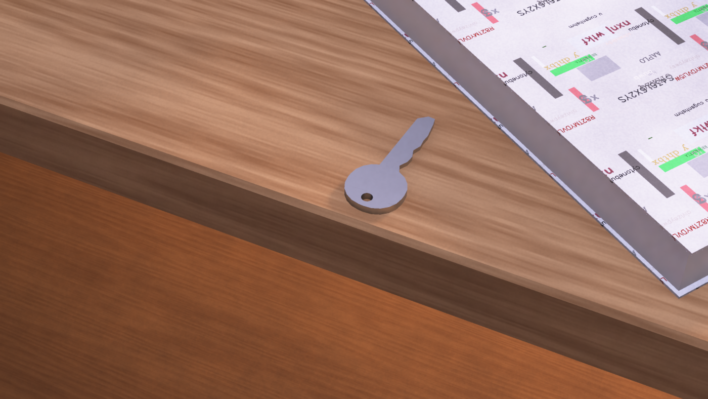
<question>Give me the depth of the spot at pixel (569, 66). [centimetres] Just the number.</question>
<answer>48.4</answer>
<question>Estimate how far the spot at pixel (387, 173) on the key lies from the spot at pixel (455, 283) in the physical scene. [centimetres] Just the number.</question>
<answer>4.5</answer>
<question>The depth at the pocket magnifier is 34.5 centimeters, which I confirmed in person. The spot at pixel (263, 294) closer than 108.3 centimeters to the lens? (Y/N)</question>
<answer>N.</answer>
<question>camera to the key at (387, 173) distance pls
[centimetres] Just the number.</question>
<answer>47</answer>
